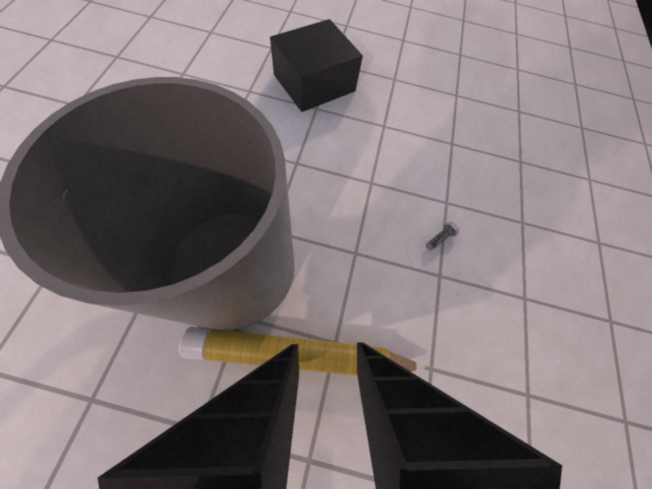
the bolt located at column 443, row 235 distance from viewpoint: 17.7 cm
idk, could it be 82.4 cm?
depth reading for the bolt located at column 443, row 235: 17.7 cm
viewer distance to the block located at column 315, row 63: 19.3 cm
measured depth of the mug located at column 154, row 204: 12.9 cm
